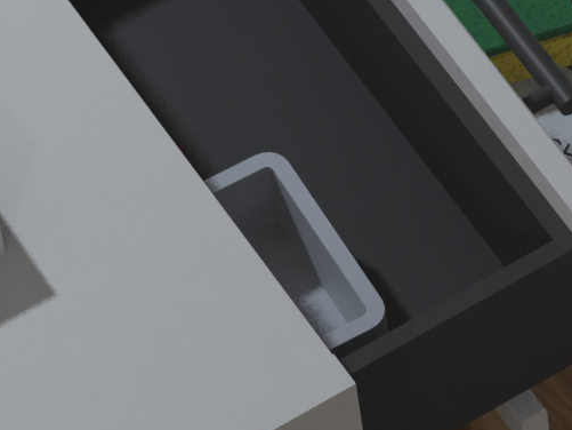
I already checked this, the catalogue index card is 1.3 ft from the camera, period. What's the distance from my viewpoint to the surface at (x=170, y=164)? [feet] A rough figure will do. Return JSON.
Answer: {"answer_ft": 9}
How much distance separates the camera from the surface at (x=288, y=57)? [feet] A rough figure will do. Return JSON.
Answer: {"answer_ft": 10}
